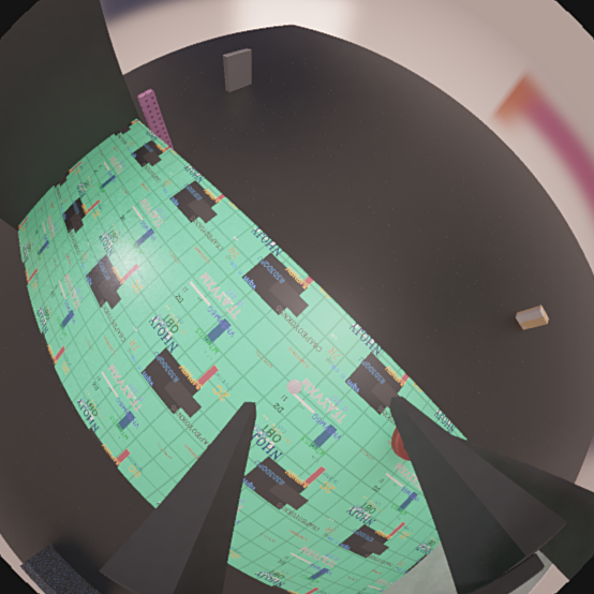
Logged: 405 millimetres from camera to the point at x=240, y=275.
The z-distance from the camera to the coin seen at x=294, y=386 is 365 millimetres.
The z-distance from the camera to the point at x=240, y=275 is 405 millimetres.
